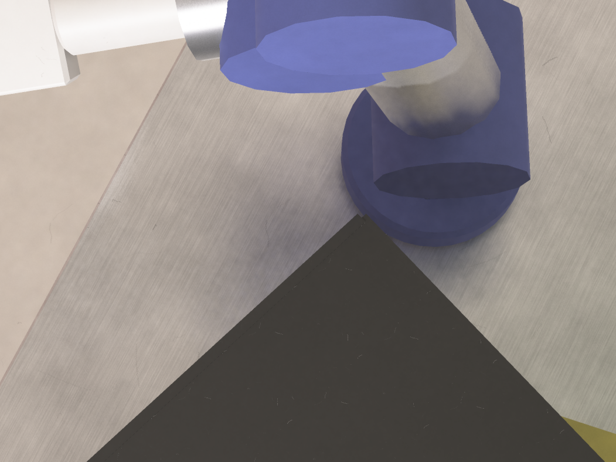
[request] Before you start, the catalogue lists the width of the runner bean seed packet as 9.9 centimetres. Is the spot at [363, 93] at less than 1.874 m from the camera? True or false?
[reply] True
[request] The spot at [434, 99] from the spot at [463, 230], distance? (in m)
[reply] The distance from the spot at [434, 99] to the spot at [463, 230] is 0.265 m.
